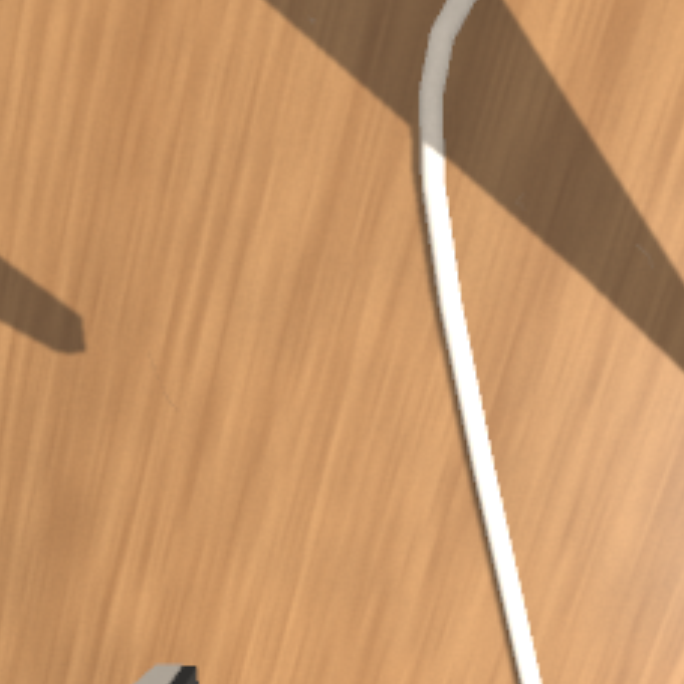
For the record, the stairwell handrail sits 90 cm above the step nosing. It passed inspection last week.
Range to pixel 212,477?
14.3 cm.
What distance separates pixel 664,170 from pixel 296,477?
8.1 cm.
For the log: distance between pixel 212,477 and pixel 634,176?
8.8 cm.
